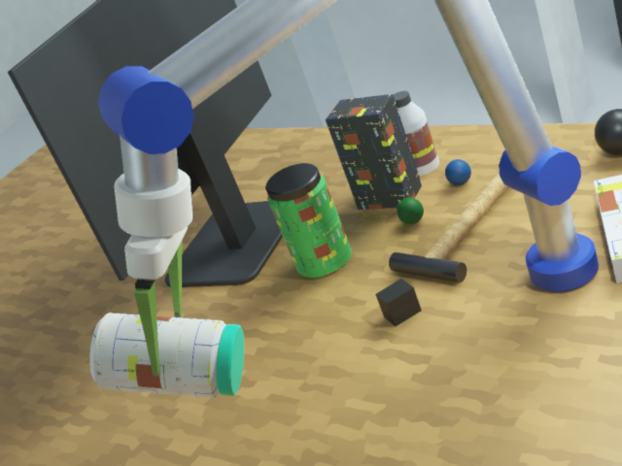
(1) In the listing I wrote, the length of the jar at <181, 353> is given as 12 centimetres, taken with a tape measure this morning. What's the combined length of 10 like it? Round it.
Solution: 120 centimetres
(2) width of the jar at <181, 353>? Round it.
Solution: approx. 6 centimetres
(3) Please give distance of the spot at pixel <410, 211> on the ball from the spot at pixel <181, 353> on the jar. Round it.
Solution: approx. 43 centimetres
